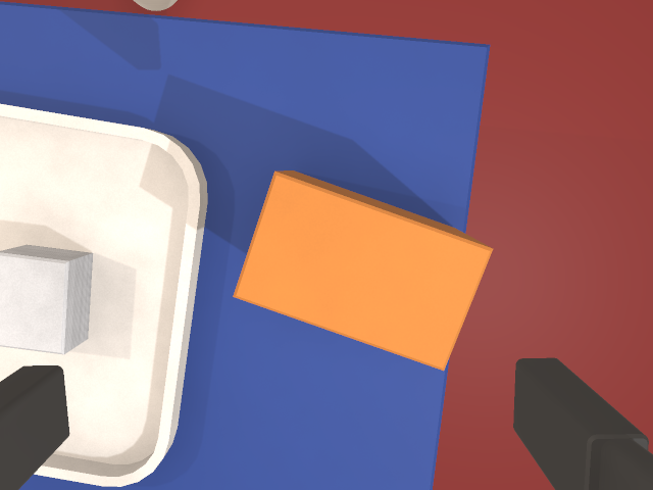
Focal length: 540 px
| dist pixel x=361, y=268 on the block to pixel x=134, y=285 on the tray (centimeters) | 15 |
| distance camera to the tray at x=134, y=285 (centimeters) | 30 |
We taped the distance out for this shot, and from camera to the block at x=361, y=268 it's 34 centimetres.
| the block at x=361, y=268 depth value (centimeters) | 34 |
